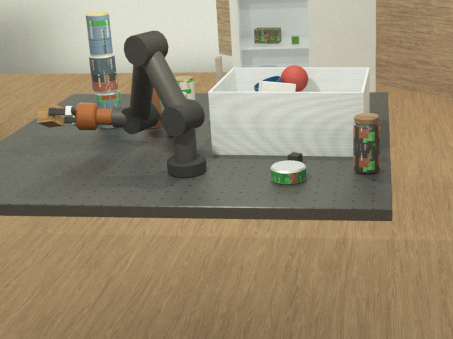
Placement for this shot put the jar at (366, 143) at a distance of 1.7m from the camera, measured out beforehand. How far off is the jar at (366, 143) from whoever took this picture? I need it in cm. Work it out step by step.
Depth ~ 170.0 cm (your figure)
Answer: 170.0 cm
